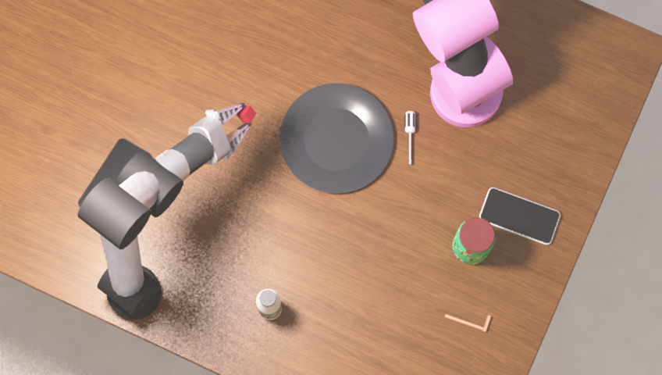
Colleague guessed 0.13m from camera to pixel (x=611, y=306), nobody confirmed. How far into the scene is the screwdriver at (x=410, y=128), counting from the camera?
~2.79m

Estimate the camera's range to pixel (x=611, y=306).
~3.6m

